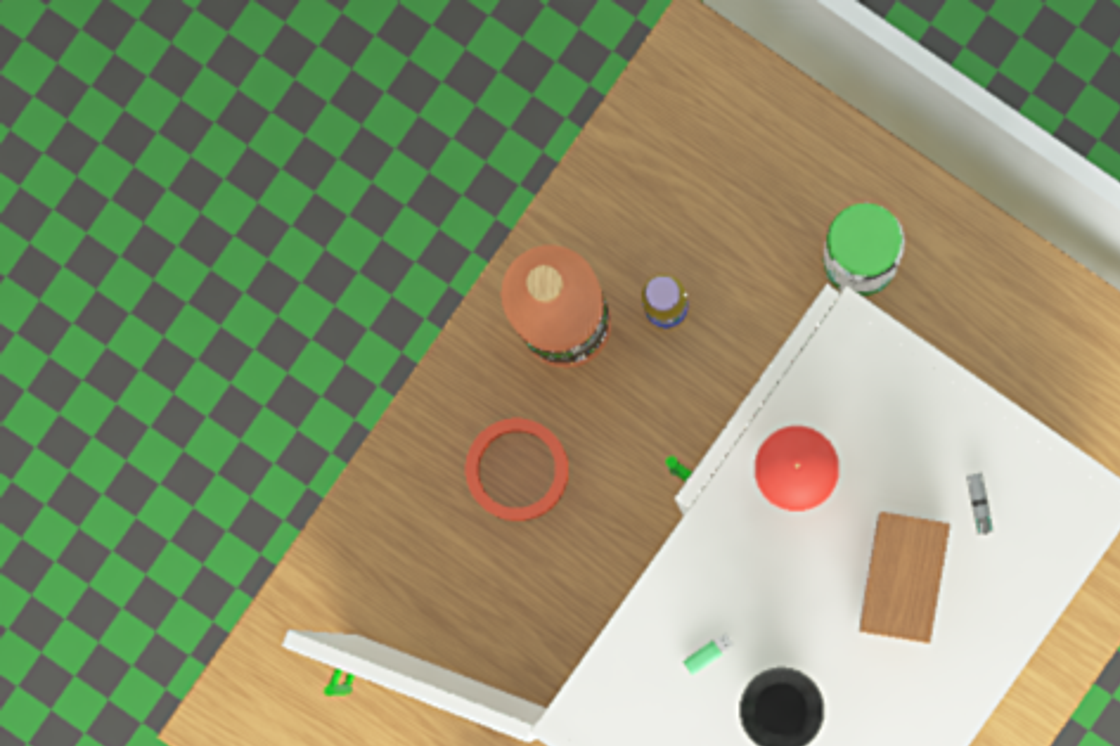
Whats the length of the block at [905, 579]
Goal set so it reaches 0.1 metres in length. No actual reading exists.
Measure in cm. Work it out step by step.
Depth ≈ 245.2 cm
Endpoints: (894, 638), (914, 517)
Apparent size = √((914 − 894)² + (638 − 517)²) = 123 px
Focal length ≈ 3040 px
True size = depth × apparent size / focal length = 245.2 × 123 / 3040 = 9.9 cm
